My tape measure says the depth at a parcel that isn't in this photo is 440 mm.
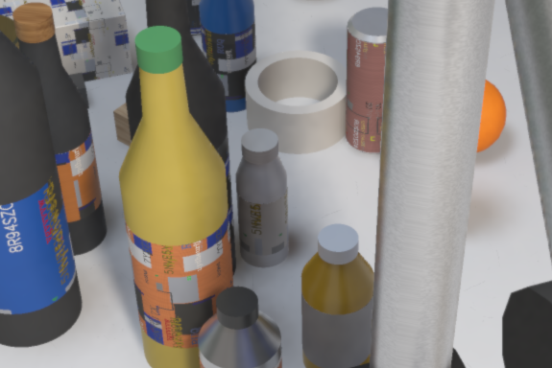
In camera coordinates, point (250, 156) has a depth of 1053 mm.
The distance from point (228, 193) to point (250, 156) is 34 mm.
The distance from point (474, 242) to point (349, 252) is 225 mm.
